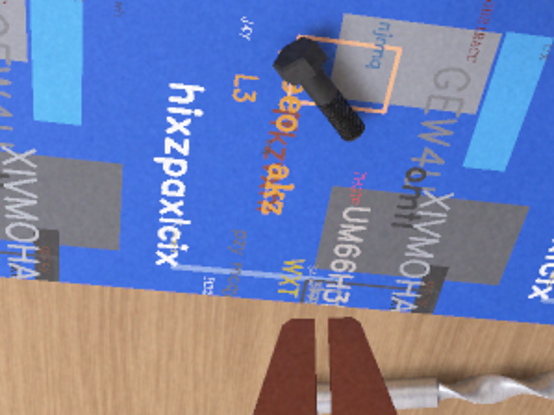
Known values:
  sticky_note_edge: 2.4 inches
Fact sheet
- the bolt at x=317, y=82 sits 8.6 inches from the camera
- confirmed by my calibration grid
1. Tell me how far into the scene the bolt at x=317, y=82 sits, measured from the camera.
The distance from the camera to the bolt at x=317, y=82 is 8.6 inches.
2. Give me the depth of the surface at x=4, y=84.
The distance between the lens and the surface at x=4, y=84 is 9.1 inches.
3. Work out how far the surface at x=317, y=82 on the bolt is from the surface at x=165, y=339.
The 3D distance between the surface at x=317, y=82 on the bolt and the surface at x=165, y=339 comes to 5.5 inches.
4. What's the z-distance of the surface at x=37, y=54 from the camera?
Along the camera's viewing axis, the surface at x=37, y=54 is 8.8 inches out.
